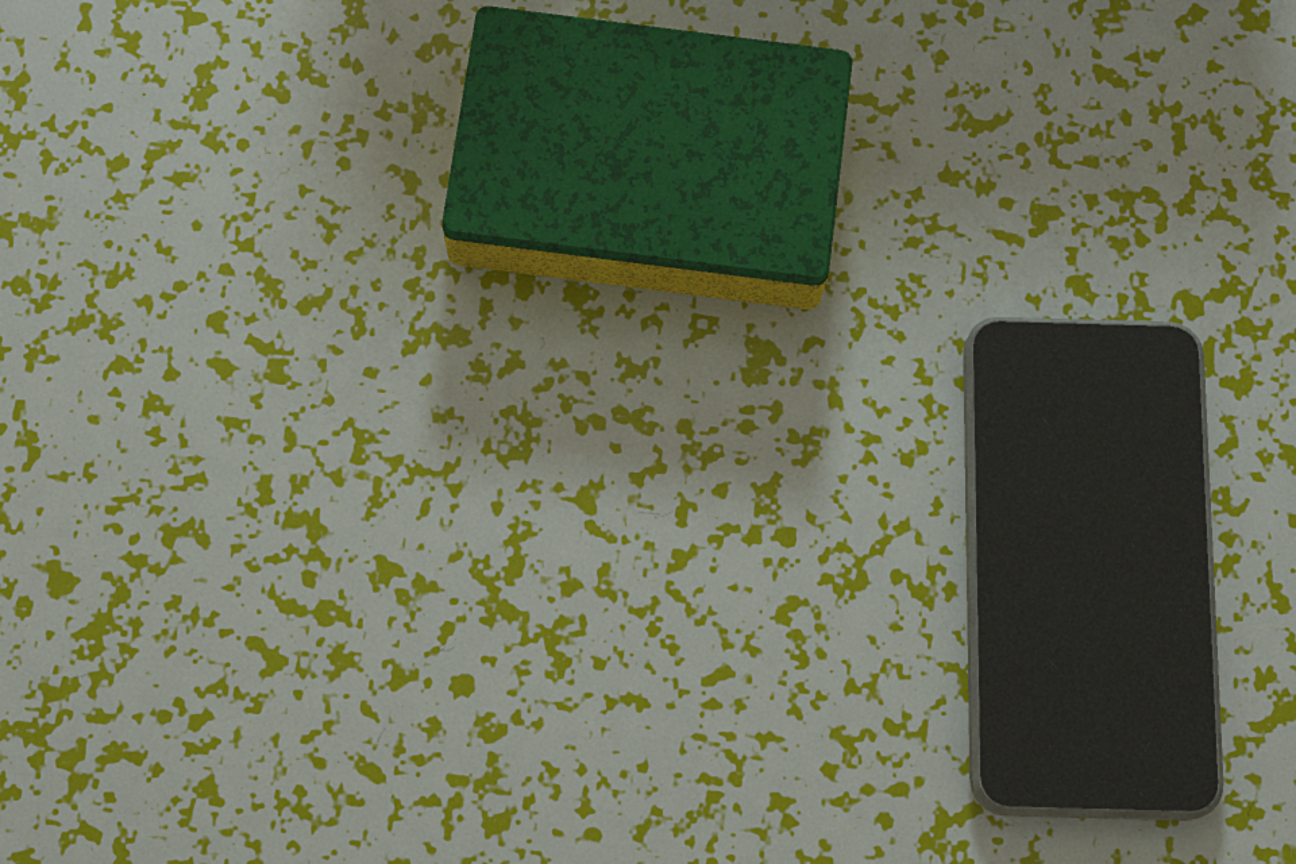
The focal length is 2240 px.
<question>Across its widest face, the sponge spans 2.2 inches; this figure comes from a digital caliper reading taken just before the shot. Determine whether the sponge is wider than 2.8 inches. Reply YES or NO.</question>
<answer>NO</answer>
